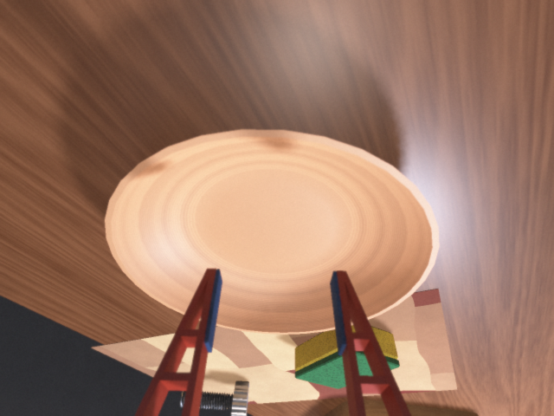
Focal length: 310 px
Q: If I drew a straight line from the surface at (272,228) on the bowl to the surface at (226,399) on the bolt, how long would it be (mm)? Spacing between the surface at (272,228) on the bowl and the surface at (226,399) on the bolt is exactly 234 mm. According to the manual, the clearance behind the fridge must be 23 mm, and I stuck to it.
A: 234 mm
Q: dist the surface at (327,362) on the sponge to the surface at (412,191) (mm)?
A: 150 mm
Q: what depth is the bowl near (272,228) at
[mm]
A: 140 mm
